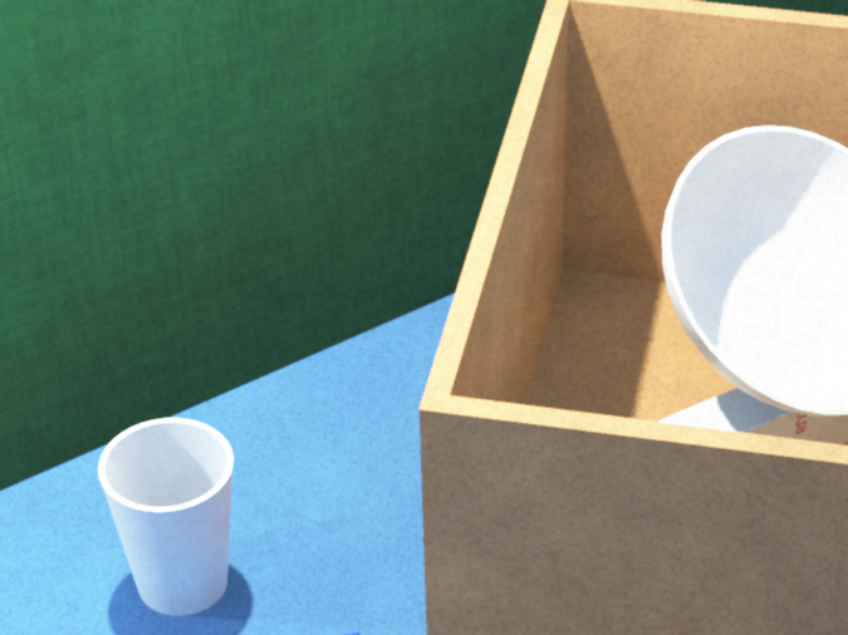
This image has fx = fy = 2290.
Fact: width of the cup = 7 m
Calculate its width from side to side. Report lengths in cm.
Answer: 7 m can't be right. It looks like about 7 cm.
